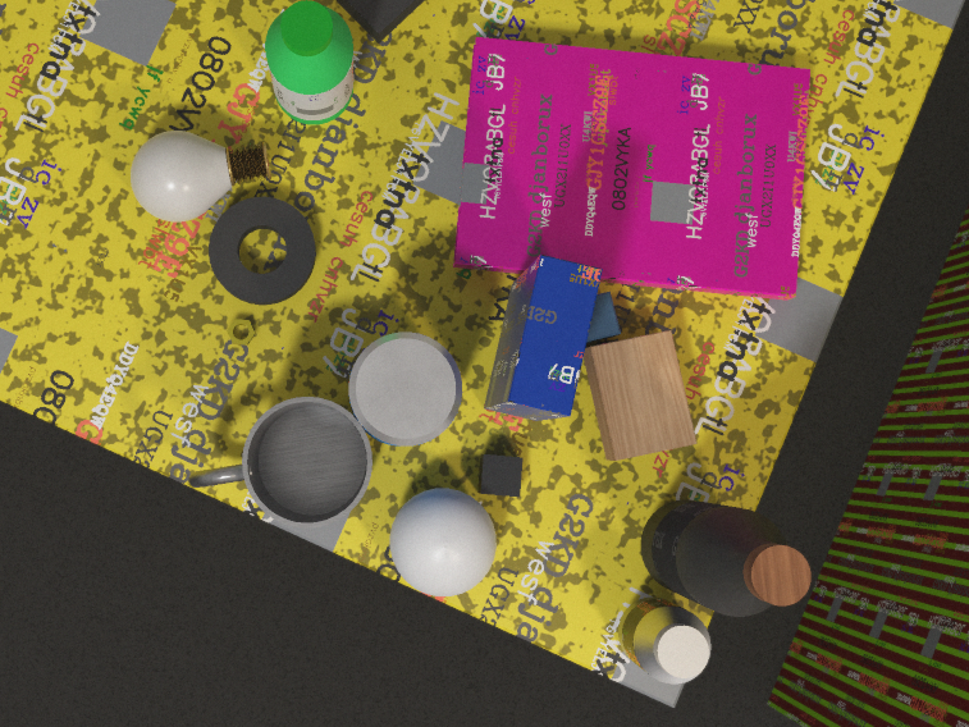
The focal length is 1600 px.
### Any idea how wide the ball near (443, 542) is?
6.4 cm.

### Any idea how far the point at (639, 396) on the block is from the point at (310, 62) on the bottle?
29.6 cm.

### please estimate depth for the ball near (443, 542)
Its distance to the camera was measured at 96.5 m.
I think there's been a mix-up: it looks like 96.5 cm, not 96.5 m.

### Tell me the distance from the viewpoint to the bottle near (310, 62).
93.7 cm.

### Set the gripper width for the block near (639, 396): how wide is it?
5.7 cm.

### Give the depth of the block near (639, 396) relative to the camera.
100.3 cm.

